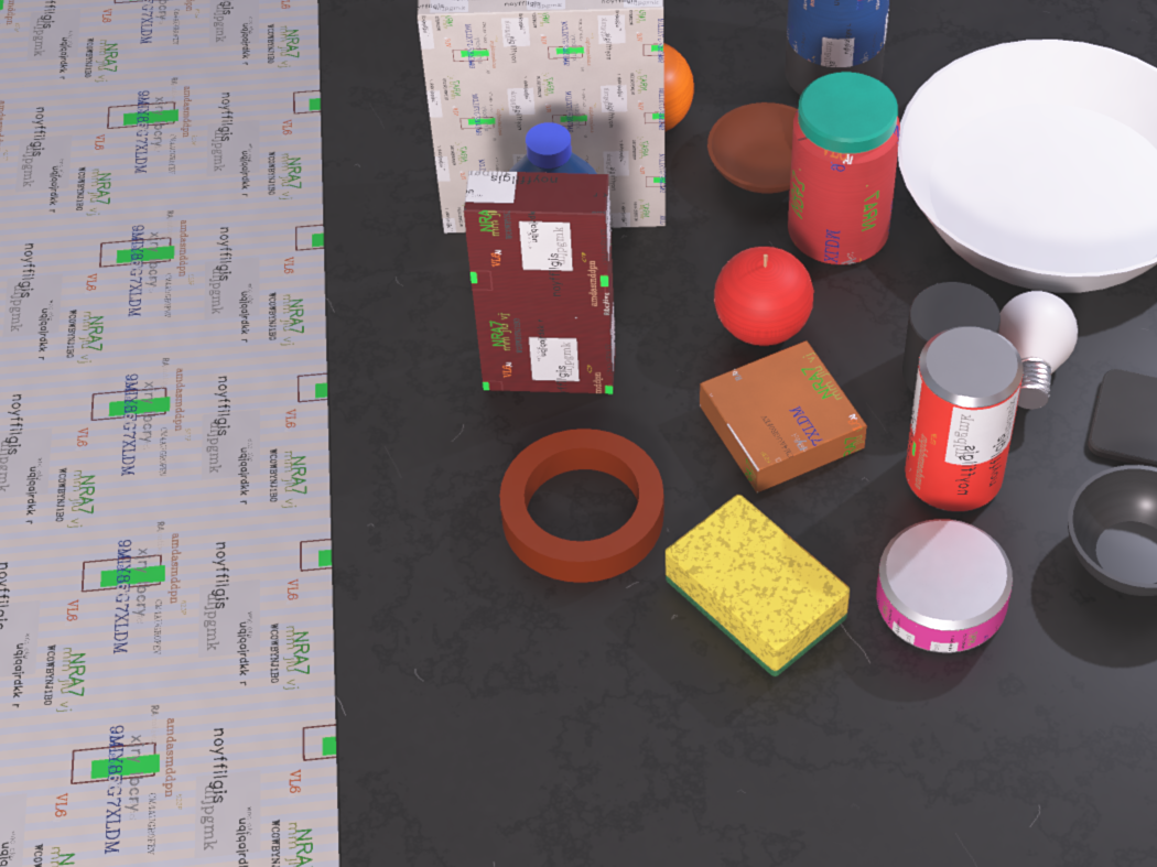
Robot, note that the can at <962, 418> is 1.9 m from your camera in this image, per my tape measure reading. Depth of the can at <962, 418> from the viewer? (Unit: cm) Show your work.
Distance from the camera = 190.0 cm, as given
Answer: 190.0 cm
